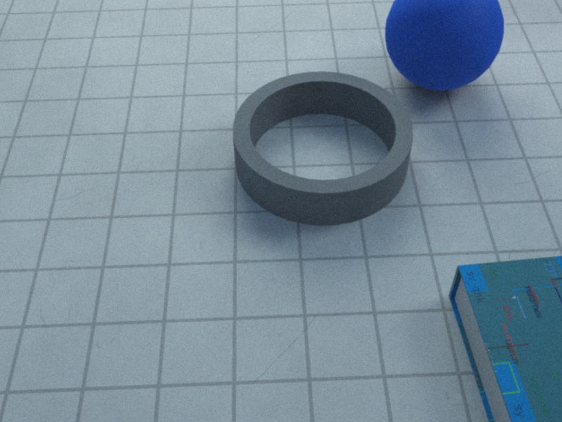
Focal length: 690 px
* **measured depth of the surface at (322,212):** 0.336 meters.
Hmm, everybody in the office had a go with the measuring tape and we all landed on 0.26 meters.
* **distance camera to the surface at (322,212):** 0.26 meters.
